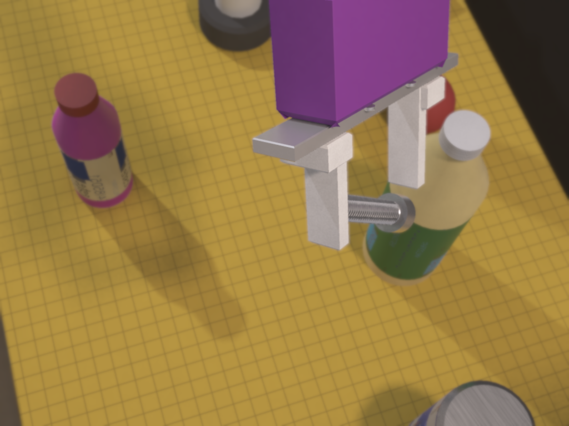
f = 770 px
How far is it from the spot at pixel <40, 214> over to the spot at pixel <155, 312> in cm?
13.5 cm
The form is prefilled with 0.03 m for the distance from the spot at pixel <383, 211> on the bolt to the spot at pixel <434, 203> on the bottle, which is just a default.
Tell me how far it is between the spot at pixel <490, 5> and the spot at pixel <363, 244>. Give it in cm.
92.4 cm
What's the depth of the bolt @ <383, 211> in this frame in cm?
34.5 cm
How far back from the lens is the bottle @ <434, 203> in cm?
52.5 cm
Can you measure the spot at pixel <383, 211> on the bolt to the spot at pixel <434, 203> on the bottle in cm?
18.9 cm
